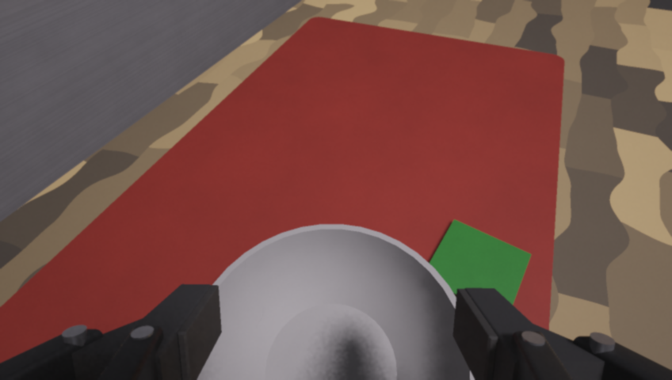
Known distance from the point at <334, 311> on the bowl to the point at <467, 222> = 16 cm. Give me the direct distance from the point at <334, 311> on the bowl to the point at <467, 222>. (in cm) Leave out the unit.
16
